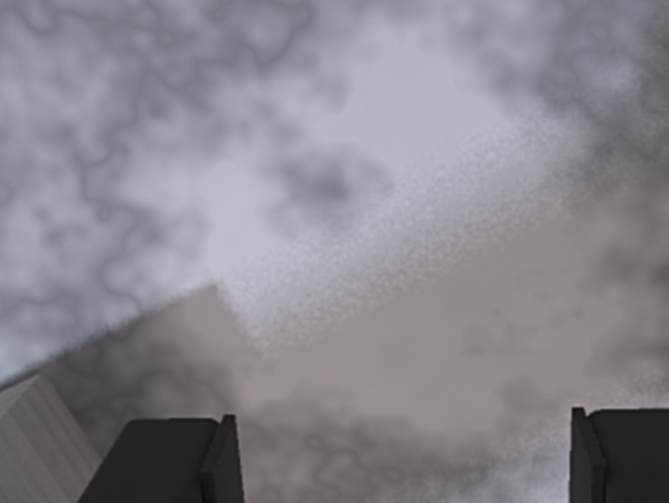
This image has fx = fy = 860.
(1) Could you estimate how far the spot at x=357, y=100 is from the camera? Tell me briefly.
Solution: Roughly 7.5 in.
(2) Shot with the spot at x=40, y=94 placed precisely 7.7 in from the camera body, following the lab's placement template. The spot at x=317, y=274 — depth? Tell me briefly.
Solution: Depth: 8 in.
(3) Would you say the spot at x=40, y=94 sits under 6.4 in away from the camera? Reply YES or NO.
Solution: NO
